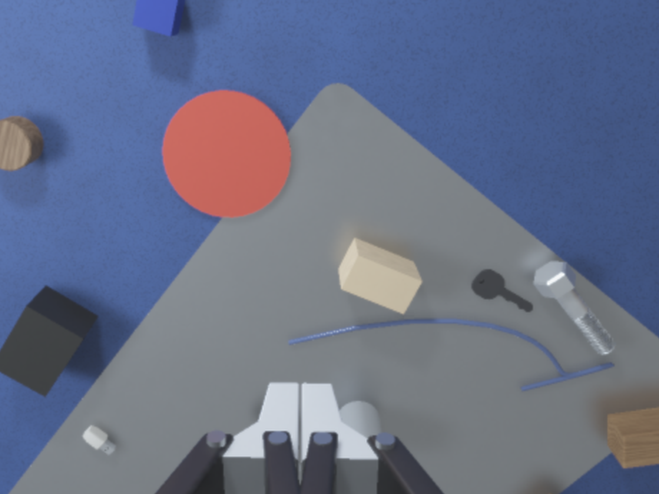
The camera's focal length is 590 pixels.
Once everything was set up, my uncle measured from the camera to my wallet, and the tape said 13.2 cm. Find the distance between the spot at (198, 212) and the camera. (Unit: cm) 45.1 cm
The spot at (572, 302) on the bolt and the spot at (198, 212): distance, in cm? 29.6 cm
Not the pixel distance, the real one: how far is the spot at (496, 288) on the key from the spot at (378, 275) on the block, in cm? 10.6 cm
